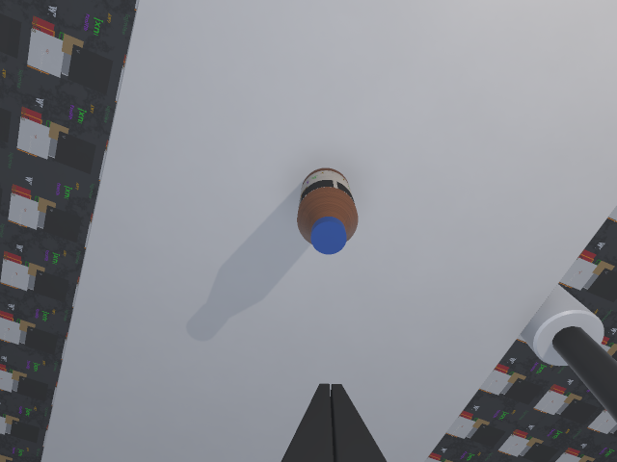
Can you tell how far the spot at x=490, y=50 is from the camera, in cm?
39.3 cm

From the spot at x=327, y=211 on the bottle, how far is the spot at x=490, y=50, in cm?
25.1 cm

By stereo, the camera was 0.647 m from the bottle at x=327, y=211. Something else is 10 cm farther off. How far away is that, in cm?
74.7 cm

